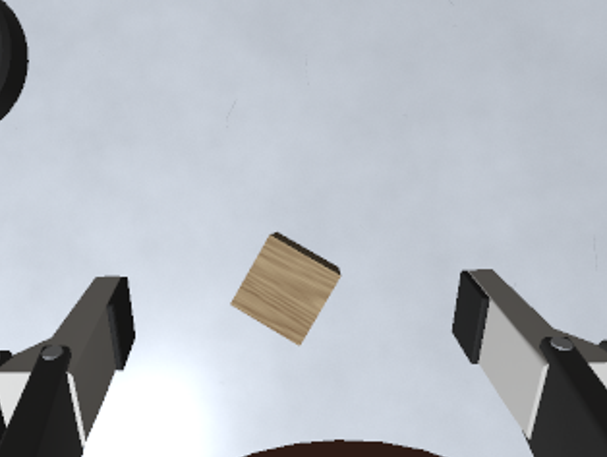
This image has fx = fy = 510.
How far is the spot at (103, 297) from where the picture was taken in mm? It's about 142 millimeters away.
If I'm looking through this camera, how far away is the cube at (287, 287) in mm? It's roughly 245 millimeters from the lens.
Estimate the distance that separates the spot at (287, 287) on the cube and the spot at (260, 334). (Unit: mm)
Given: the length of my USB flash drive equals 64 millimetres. They're about 54 millimeters apart.
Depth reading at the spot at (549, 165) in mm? 277 millimeters from the camera.
